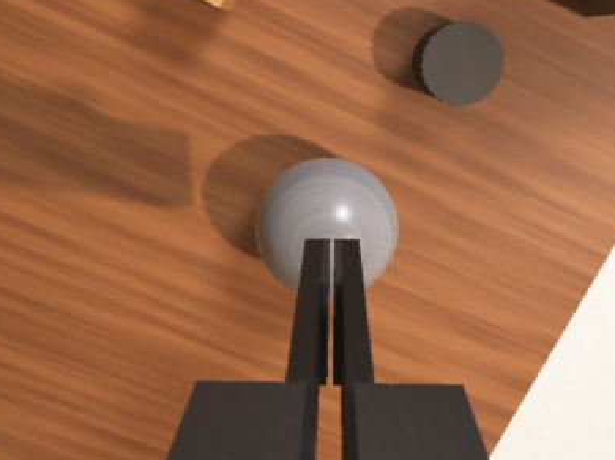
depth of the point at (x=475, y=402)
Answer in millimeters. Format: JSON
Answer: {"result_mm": 234}
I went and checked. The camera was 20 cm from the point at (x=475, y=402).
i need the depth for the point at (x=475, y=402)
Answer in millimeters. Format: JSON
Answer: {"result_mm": 200}
